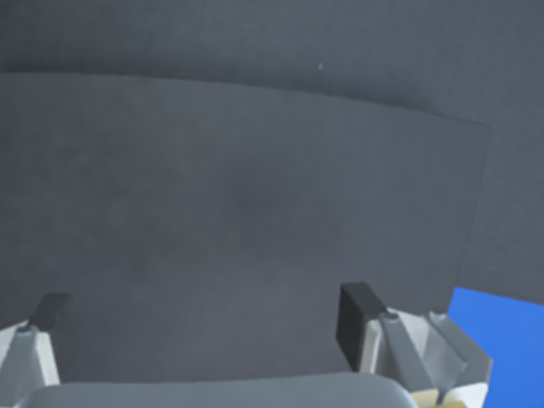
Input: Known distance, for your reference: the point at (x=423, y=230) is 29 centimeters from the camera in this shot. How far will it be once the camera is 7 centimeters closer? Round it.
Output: Going by the figure you gave, it's 22 centimeters.
